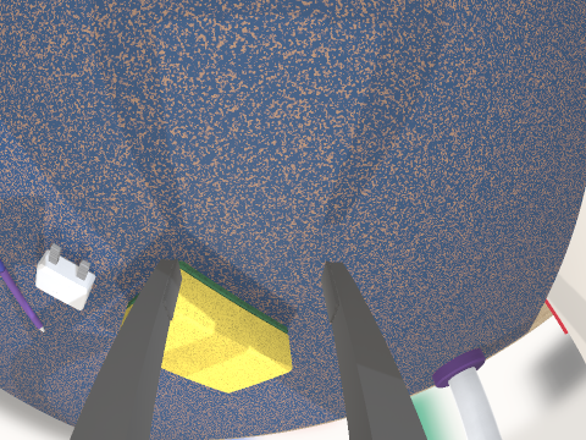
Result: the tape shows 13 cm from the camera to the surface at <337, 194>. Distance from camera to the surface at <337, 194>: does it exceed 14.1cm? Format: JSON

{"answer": false}

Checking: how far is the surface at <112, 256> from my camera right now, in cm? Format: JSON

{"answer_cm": 13.2}

